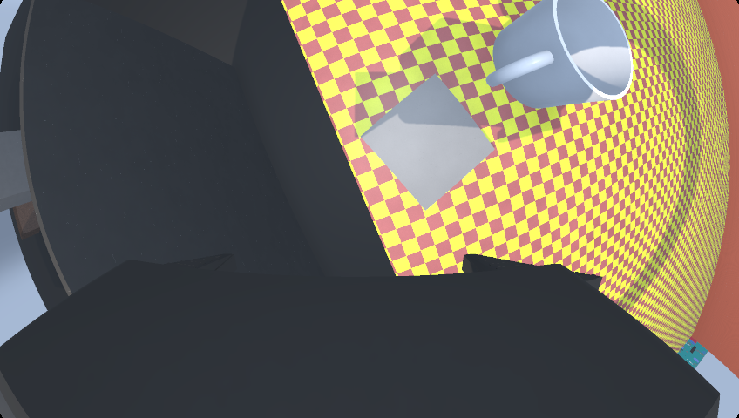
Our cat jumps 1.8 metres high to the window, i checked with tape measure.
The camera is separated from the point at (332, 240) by 0.983 metres.
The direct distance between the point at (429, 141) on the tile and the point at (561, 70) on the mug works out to 0.119 metres.
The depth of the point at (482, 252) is 0.235 metres.
